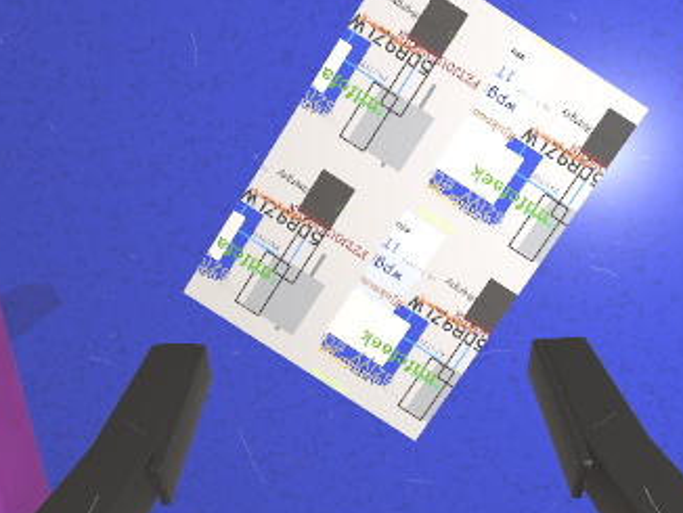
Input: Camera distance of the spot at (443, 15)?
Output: 37.2 cm.
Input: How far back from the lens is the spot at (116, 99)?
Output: 40.5 cm.
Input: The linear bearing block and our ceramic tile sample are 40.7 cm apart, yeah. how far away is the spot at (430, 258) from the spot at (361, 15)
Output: 18.1 cm.
